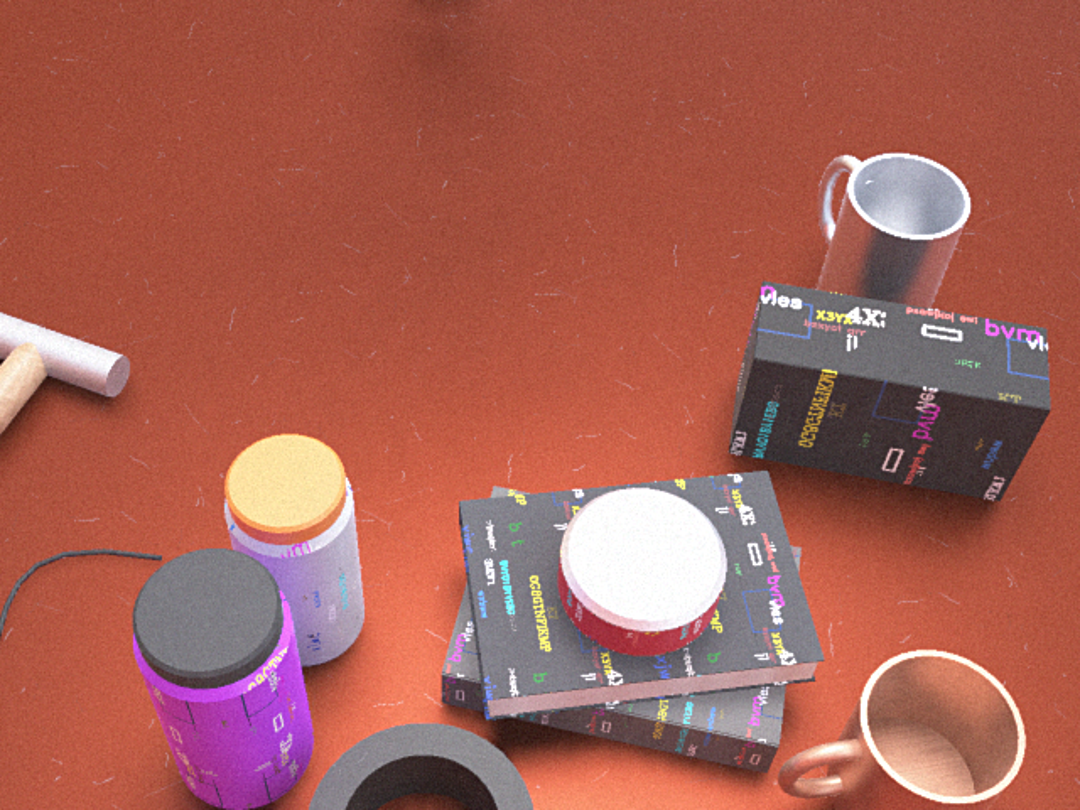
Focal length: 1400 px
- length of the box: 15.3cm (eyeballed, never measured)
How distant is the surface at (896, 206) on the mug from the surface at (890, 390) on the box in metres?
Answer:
0.172 meters
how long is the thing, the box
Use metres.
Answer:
Probably 0.173 meters.
